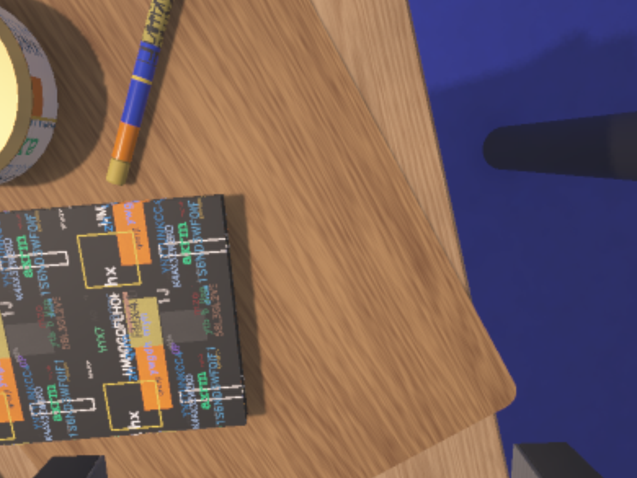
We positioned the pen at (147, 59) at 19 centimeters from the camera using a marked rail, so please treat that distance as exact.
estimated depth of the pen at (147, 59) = 19 centimeters.
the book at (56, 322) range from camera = 19.8 centimeters.
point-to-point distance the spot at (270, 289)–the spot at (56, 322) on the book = 8.1 centimeters.
